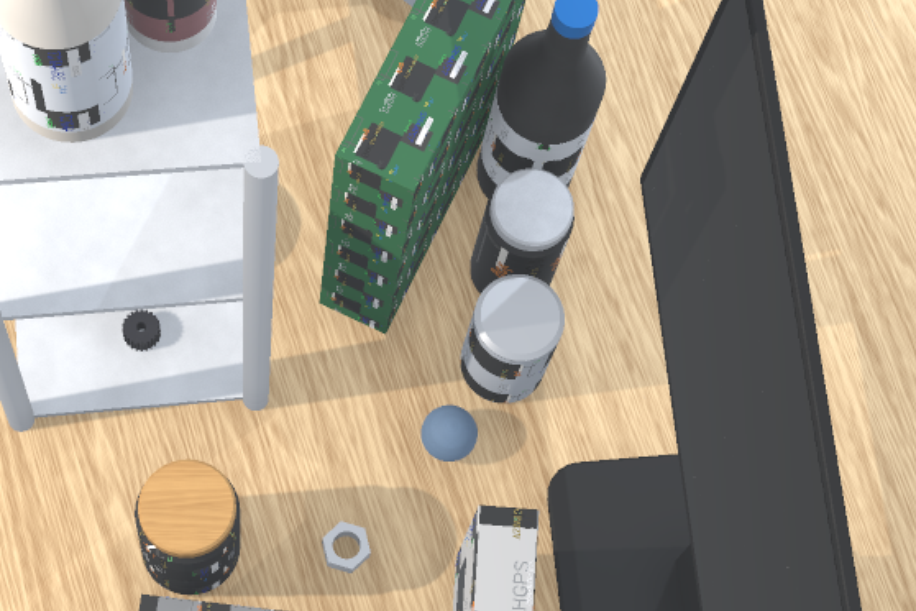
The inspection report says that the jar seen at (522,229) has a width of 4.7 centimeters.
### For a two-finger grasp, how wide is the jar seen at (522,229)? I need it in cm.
4.7 centimeters

